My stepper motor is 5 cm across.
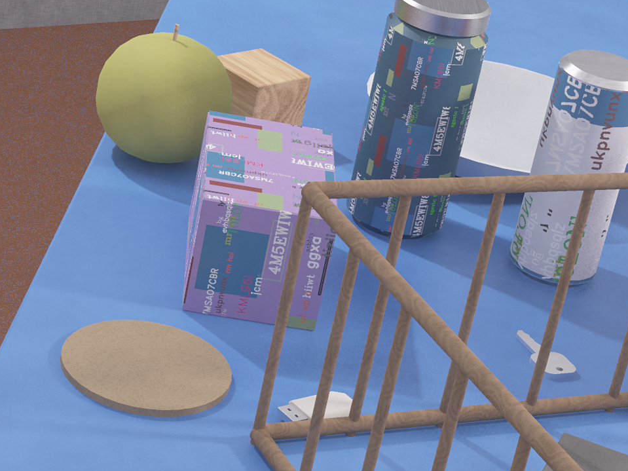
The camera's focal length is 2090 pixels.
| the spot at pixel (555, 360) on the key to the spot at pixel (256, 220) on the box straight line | 18.6 cm |
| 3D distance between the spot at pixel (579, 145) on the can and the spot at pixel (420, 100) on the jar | 9.5 cm |
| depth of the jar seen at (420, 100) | 121.1 cm |
